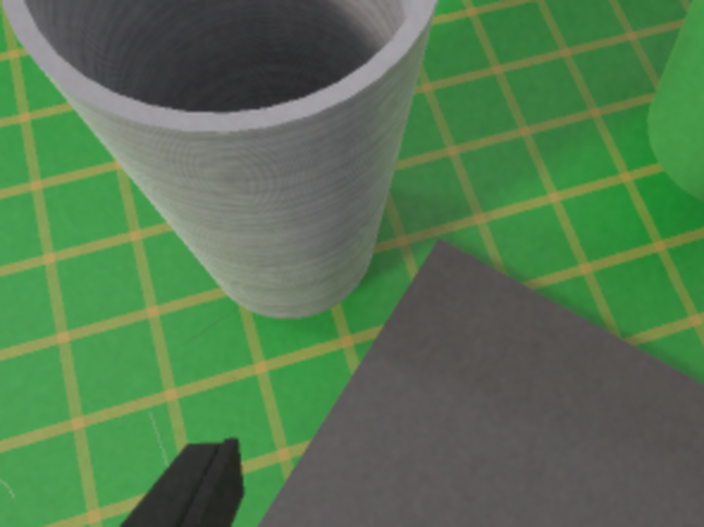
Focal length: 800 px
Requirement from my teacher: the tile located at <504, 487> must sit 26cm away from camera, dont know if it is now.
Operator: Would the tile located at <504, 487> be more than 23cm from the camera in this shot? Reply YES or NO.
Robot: NO.
